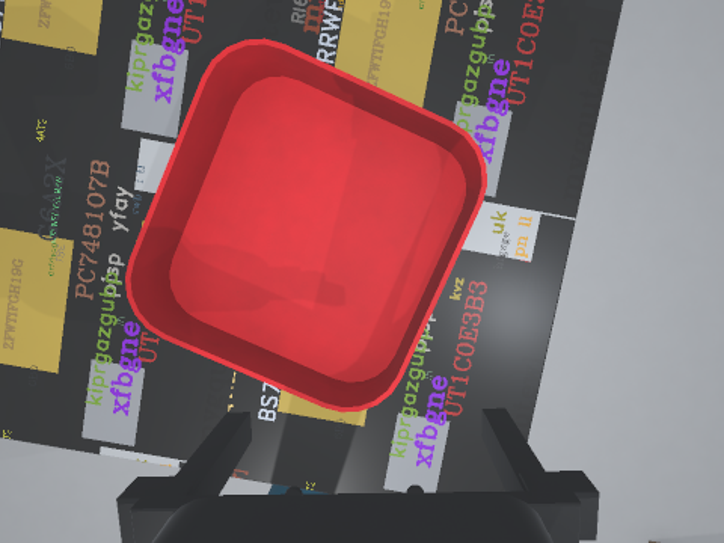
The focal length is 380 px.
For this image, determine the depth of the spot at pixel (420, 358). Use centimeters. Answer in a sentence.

Relative to the camera, the spot at pixel (420, 358) sits at a depth of 33.5 centimeters.

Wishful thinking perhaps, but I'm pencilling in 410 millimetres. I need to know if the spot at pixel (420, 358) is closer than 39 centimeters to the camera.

yes

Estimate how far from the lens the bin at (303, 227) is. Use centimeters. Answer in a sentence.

The camera is separated from the bin at (303, 227) by 32.9 centimeters.

